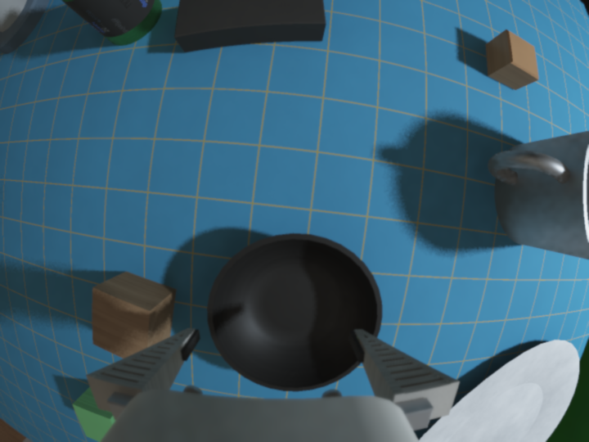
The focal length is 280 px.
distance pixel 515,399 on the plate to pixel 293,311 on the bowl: 0.26 metres
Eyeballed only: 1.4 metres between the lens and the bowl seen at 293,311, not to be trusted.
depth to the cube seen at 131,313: 0.13 metres
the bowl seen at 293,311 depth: 0.17 metres
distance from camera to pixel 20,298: 0.17 metres
